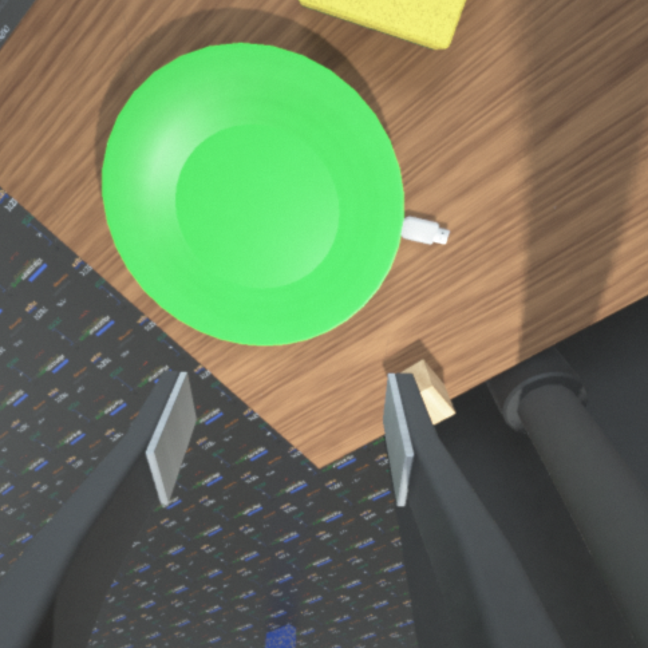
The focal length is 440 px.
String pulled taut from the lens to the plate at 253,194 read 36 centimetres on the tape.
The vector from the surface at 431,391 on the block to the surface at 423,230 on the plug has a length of 15 centimetres.
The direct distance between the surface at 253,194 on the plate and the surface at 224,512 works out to 164 centimetres.
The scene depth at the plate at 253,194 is 36 centimetres.
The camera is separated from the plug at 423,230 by 37 centimetres.
